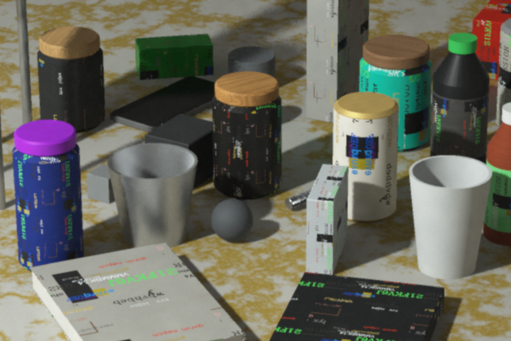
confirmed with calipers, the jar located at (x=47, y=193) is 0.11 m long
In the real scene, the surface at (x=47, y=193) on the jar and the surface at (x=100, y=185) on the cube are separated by 0.15 m, point to point.
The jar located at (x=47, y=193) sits 1.65 m from the camera.
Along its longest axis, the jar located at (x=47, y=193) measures 0.11 m.
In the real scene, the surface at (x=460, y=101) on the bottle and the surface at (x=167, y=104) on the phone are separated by 0.29 m, point to point.
